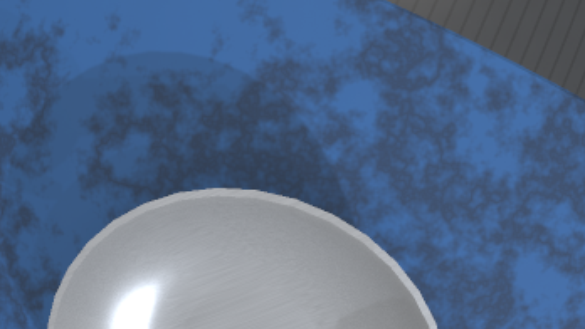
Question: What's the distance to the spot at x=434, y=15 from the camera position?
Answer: About 105.2 cm.

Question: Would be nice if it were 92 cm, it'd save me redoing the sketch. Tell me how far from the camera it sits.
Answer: About 105.2 cm.

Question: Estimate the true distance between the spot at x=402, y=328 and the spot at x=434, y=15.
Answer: About 92.6 cm.

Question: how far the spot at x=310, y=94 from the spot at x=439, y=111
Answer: About 6 cm.

